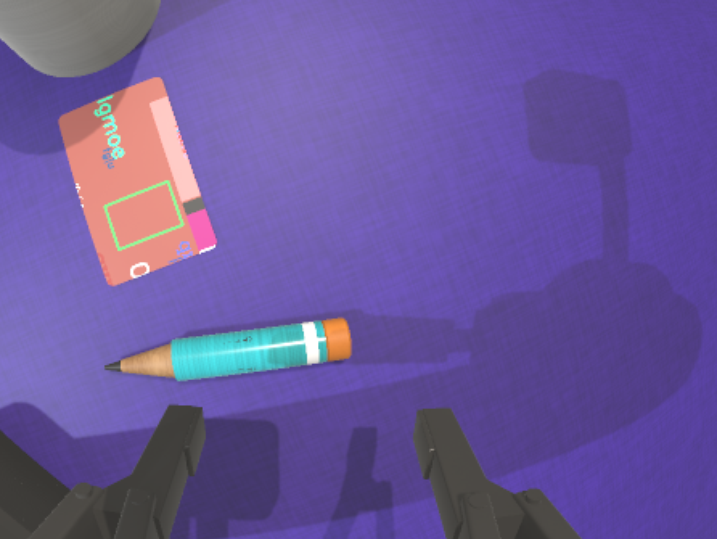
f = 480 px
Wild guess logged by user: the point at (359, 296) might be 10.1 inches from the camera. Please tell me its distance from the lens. About 8.7 inches.
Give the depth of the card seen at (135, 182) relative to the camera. It's 7.7 inches away.
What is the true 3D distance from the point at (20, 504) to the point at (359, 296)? 7.2 inches or so.
